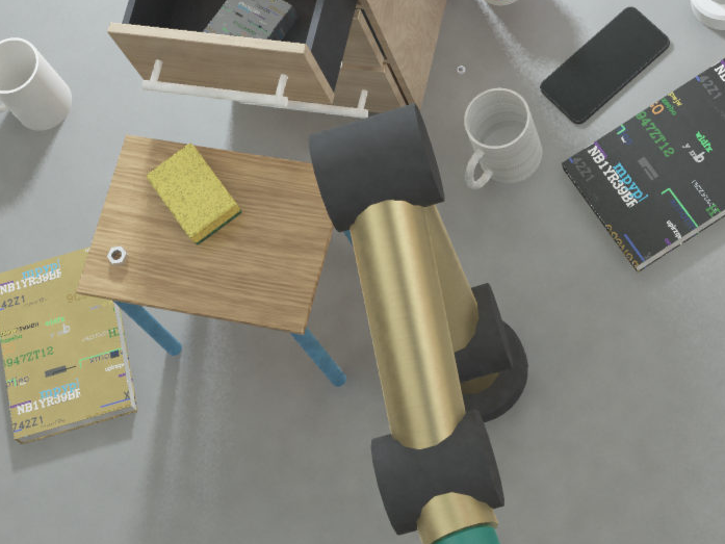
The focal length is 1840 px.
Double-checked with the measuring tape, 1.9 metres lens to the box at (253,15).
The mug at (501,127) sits 2.1 metres from the camera.
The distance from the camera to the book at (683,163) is 2 metres.
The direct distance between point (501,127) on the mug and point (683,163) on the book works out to 0.2 metres.
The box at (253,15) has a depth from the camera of 1.9 metres.
